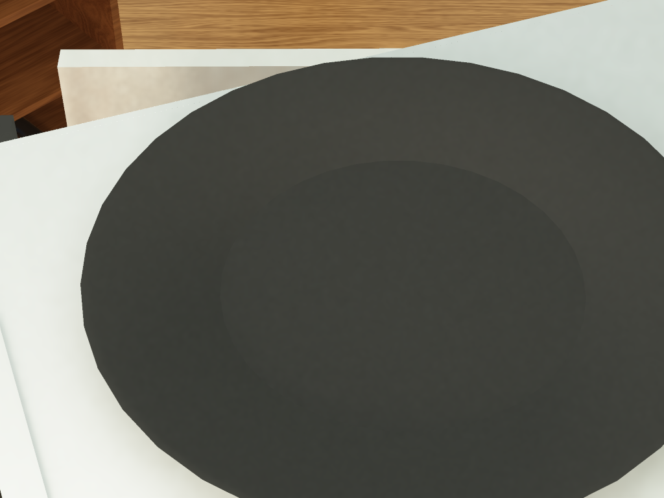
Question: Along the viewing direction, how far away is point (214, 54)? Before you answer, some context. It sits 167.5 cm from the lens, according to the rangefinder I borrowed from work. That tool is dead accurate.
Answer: 167.5 cm

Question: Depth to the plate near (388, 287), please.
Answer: 85.8 cm

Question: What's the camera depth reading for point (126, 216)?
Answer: 87.5 cm

